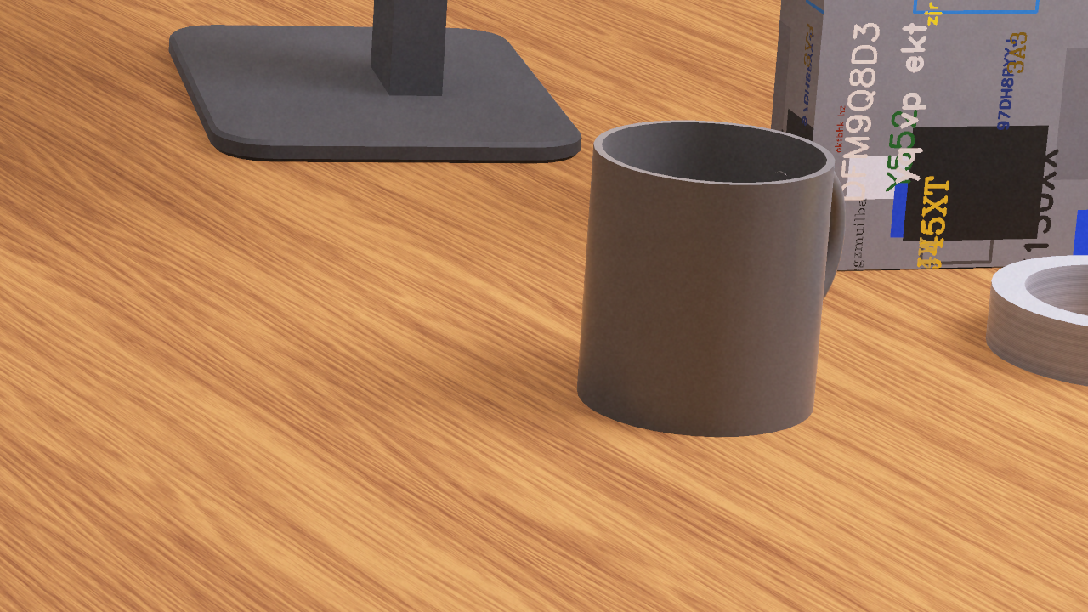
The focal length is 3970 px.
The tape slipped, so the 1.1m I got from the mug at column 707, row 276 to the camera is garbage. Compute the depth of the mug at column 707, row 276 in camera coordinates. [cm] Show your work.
Real size ≈ 9.1 cm
Opposite edges: (584, 270), (829, 287)
Apparent size = √((829 - 584)² + (287 - 270)²) = 246 px
Depth = focal length × real size / apparent size = 3970 × 9.1 / 246 = 146.9 cm
